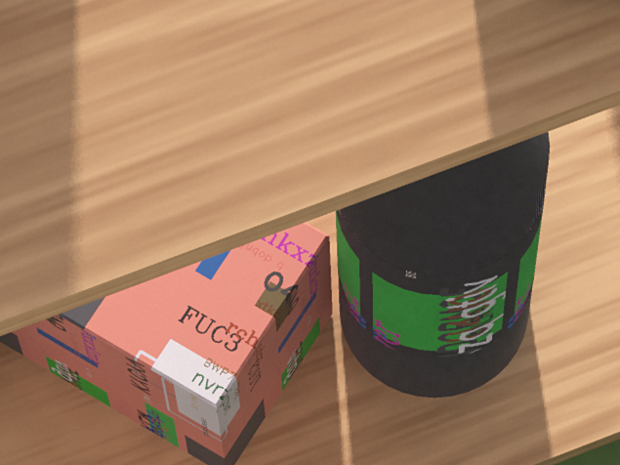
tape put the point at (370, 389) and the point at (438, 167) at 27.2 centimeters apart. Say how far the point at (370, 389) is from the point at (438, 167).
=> I get 27.2 centimeters.
